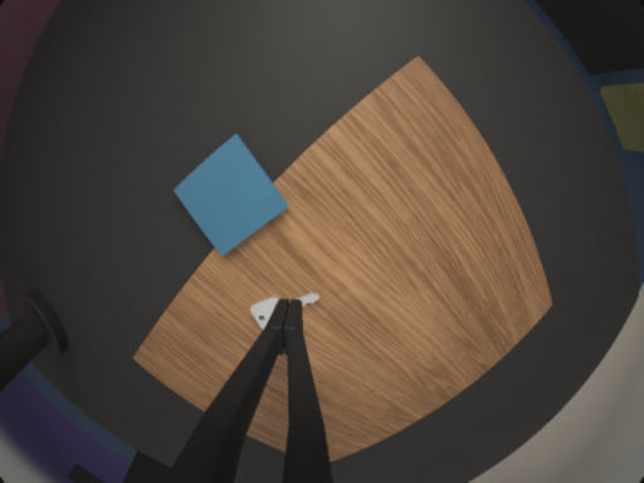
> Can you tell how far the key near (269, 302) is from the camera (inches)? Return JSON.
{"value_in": 6}
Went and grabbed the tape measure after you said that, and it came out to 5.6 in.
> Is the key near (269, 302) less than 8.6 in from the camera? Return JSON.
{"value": true}
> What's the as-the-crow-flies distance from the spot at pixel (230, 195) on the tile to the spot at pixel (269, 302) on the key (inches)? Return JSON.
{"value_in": 2.6}
